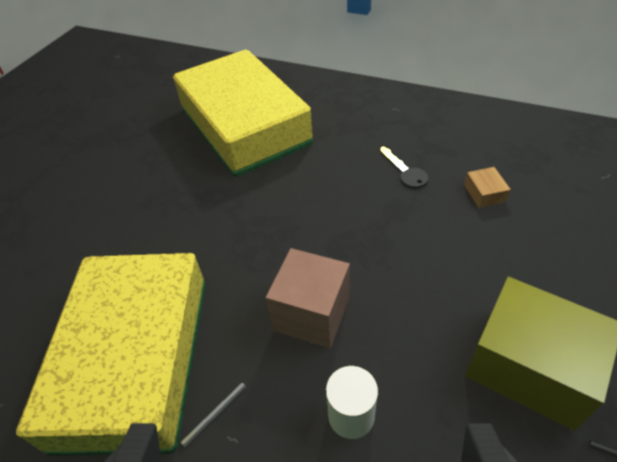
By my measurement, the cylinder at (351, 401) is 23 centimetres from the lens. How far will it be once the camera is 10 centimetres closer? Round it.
13 centimetres.

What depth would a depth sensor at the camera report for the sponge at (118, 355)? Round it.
25 centimetres.

